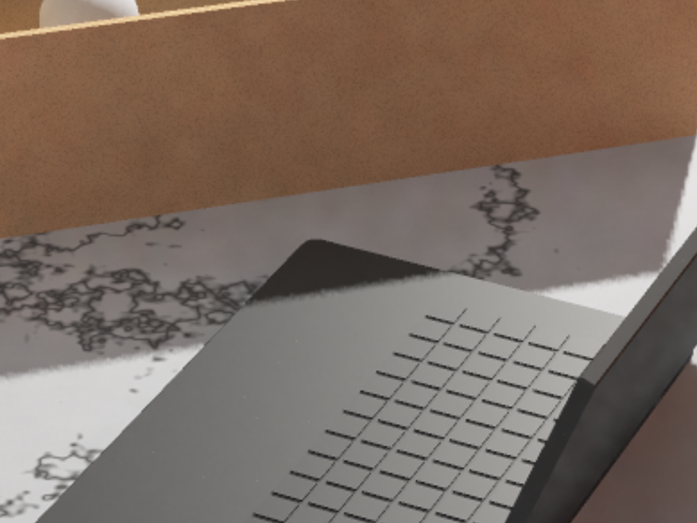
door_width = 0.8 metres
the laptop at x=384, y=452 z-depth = 1.68 metres
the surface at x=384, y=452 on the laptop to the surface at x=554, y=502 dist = 0.18 metres
